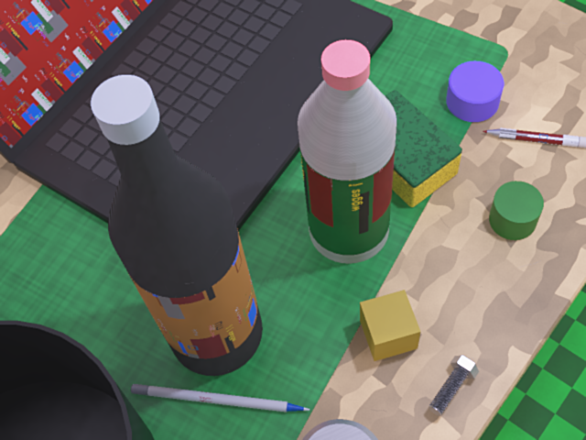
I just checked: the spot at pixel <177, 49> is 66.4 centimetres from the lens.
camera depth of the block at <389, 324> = 51.1 centimetres
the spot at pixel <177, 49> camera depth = 66.4 centimetres
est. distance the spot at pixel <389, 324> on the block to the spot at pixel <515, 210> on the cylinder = 12.4 centimetres
